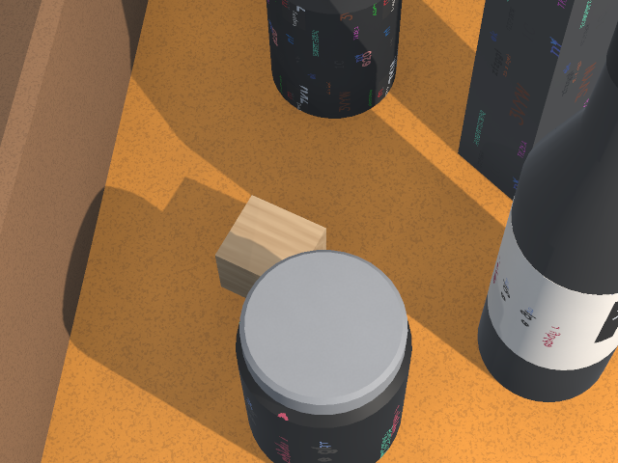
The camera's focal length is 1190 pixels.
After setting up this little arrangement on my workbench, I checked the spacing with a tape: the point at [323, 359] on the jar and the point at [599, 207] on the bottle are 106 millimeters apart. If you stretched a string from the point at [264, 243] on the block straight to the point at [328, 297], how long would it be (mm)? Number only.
83
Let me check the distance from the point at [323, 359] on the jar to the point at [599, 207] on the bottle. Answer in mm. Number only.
106
